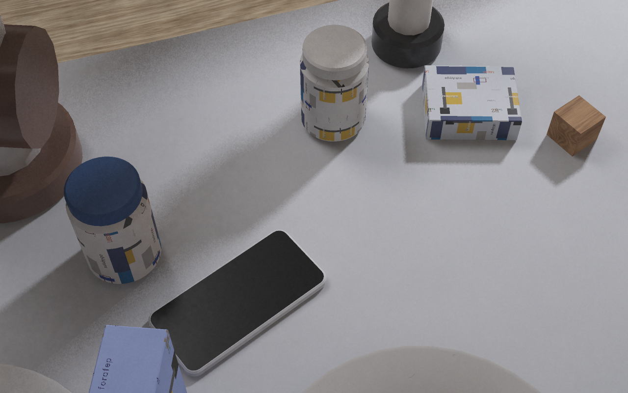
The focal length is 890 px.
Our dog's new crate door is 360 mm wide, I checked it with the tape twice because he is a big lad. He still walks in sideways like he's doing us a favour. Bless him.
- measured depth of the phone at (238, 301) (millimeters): 737
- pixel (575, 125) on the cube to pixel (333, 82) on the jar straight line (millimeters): 227
